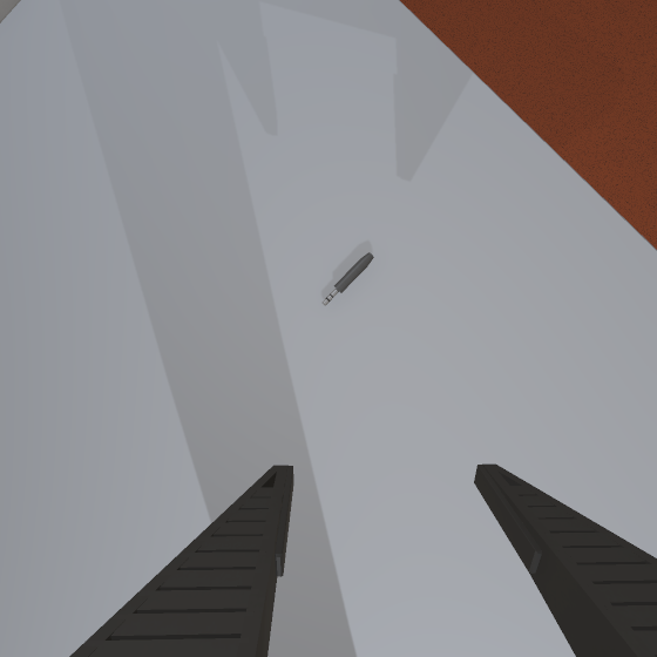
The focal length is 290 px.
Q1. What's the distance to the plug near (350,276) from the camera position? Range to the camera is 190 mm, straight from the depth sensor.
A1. 190 mm

